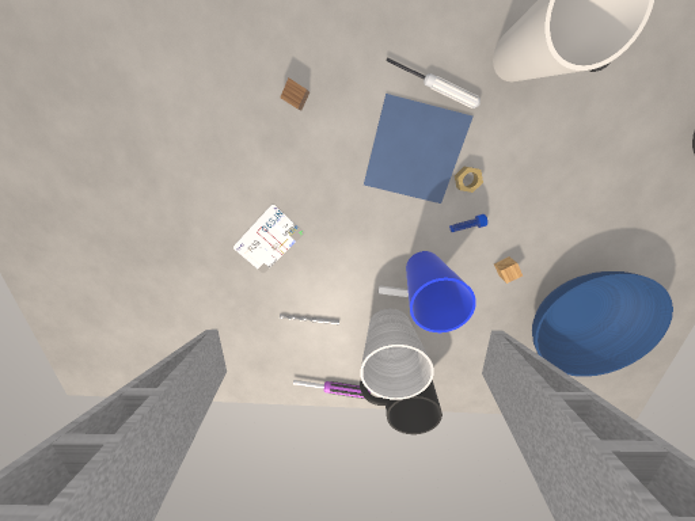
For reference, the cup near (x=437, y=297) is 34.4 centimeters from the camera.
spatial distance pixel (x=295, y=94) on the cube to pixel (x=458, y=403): 51.1 centimeters
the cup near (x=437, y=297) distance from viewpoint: 34.4 centimeters
